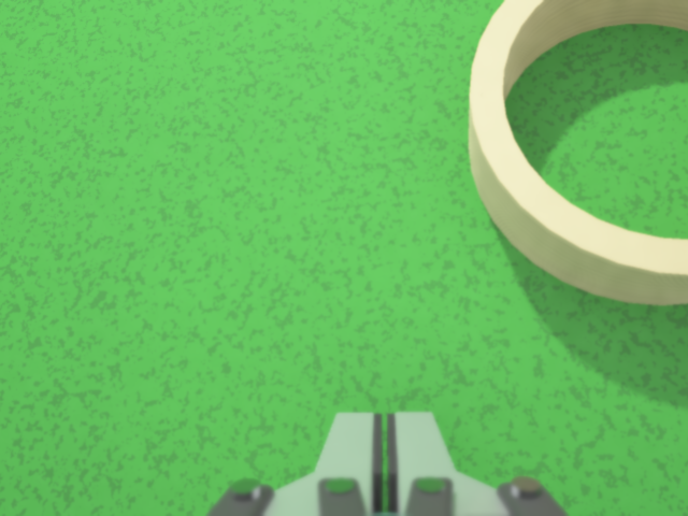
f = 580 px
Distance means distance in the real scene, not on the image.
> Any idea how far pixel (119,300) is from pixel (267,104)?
2.8 inches
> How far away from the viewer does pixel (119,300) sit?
6.5 inches
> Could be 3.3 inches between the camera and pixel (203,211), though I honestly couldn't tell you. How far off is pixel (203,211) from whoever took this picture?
6.6 inches
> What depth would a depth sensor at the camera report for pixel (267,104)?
7 inches
